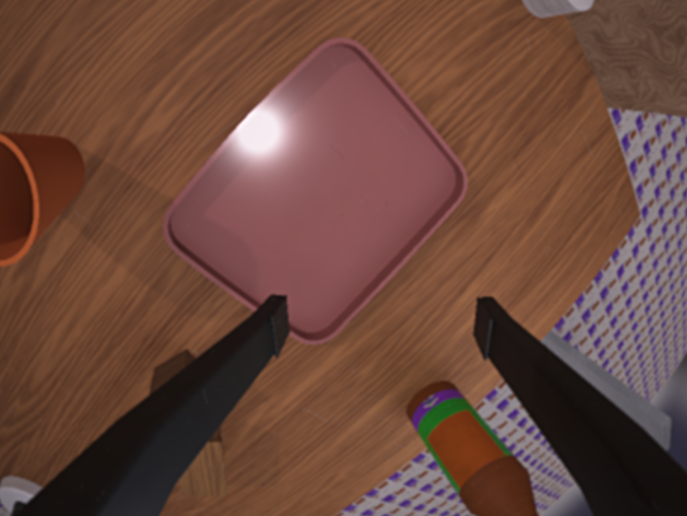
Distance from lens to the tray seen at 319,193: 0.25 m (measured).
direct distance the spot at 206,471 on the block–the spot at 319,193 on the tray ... 0.25 m
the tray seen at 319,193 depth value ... 0.25 m
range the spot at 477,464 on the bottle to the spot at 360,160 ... 0.25 m
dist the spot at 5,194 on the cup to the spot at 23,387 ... 0.19 m
